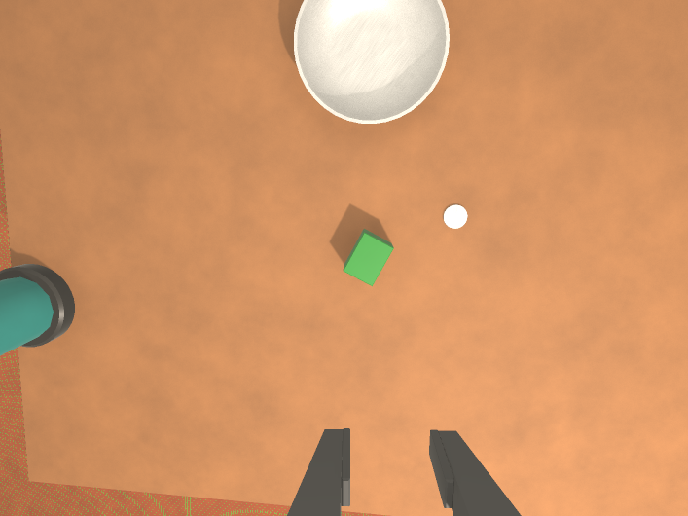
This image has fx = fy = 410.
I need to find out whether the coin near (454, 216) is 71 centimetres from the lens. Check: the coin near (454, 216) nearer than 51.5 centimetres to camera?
yes
